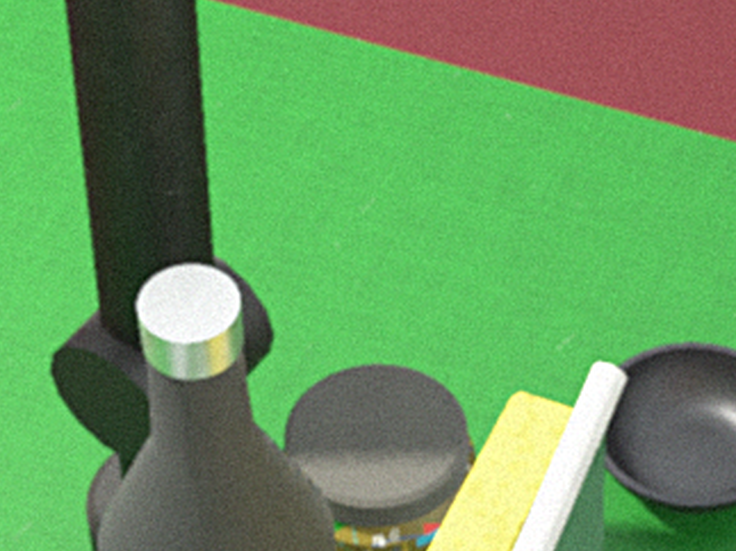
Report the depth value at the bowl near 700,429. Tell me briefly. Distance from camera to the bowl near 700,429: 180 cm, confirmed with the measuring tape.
According to the information above, 180 cm.

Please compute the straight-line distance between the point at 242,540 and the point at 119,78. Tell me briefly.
20.1 cm

